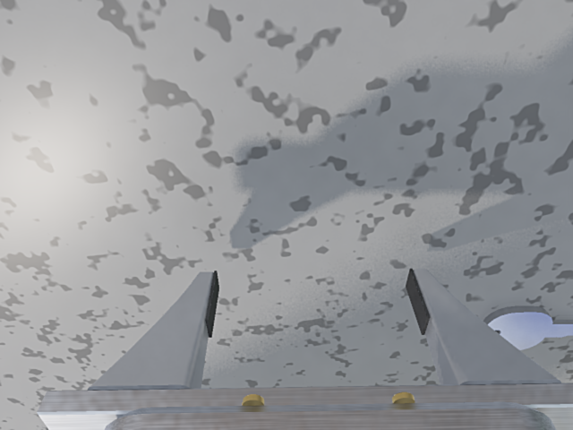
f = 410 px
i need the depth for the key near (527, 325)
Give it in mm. 164 millimeters
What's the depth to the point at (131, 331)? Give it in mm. 173 millimeters
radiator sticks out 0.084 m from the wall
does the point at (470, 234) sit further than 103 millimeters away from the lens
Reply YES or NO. YES
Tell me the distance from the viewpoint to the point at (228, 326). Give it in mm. 171 millimeters
